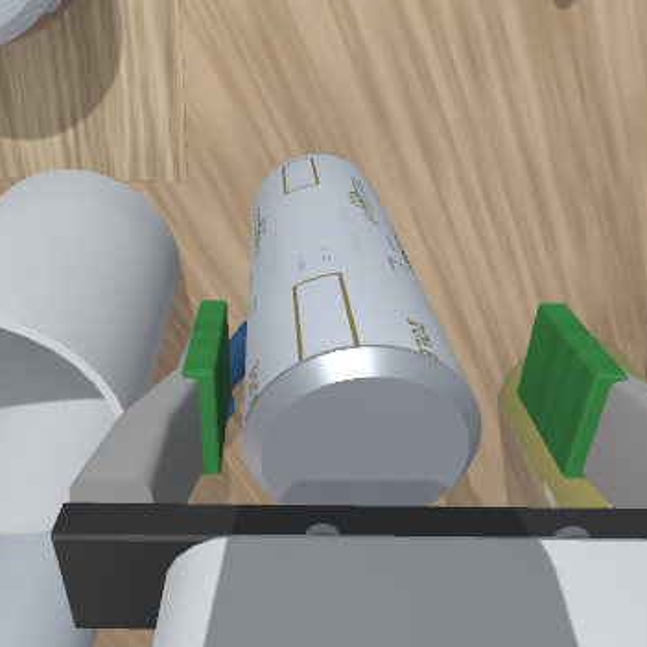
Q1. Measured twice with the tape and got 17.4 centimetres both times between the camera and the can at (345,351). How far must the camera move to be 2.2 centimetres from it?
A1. 15.2 centimetres

